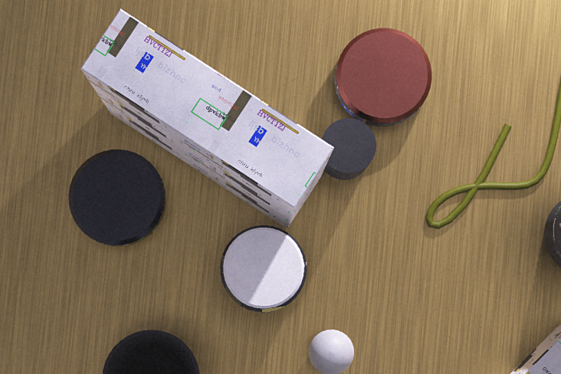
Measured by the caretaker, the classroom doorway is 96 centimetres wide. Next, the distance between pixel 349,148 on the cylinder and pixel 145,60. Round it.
About 27 centimetres apart.
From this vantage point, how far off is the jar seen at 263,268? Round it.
Around 144 centimetres.
